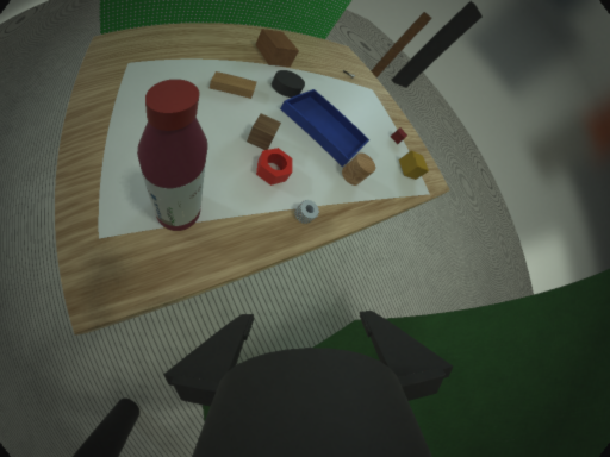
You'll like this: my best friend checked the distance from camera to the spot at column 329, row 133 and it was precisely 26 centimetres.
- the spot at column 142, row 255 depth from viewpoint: 13.6 centimetres.
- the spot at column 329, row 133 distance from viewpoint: 26 centimetres.
